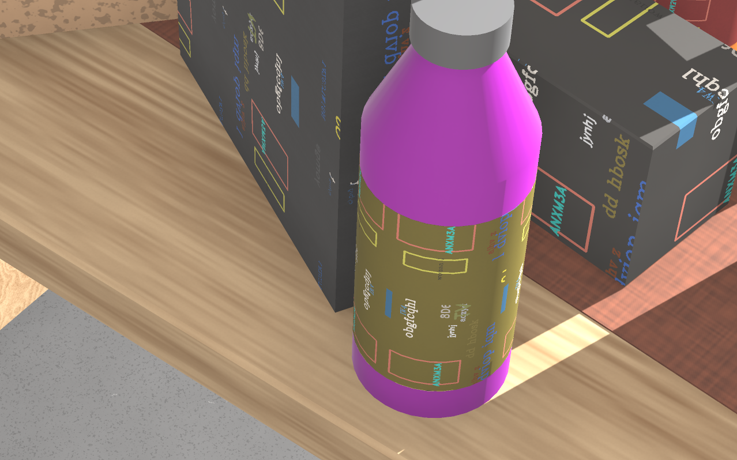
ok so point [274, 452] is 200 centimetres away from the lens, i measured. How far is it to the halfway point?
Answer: 100 centimetres
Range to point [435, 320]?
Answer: approx. 75.4 centimetres
